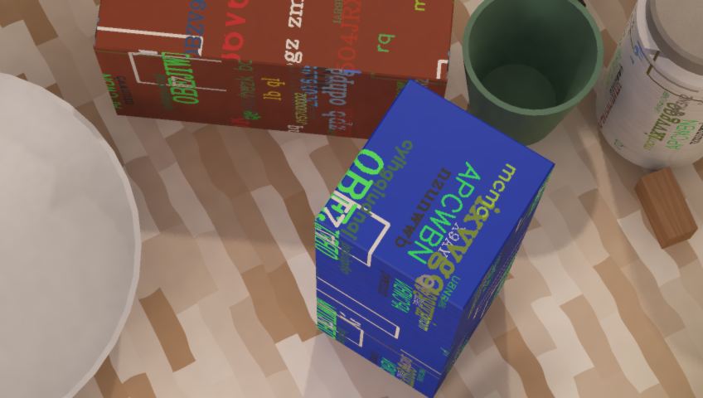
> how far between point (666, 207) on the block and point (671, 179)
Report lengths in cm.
1.6 cm
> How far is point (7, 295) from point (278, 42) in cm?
19.4 cm
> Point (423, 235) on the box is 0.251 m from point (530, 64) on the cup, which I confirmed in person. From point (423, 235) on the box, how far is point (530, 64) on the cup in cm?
25.1 cm
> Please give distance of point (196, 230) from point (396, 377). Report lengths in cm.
12.8 cm
